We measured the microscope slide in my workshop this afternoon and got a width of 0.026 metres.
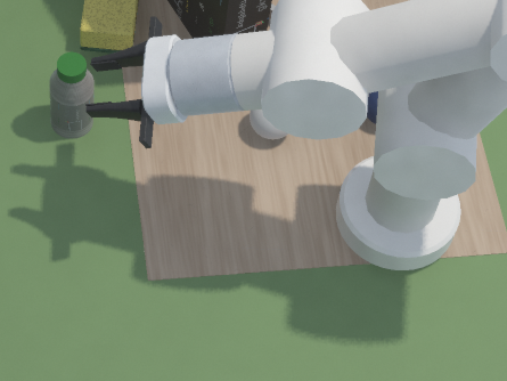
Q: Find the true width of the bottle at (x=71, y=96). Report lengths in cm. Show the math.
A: Depth ≈ 154.8 cm
Endpoints: (50, 95), (92, 95)
Size in pixels = 92 - 50 = 42 px
Focal length ≈ 1510 px
True size = depth * size in pixels / focal length = 154.8 * 42 / 1510 = 4.3 cm
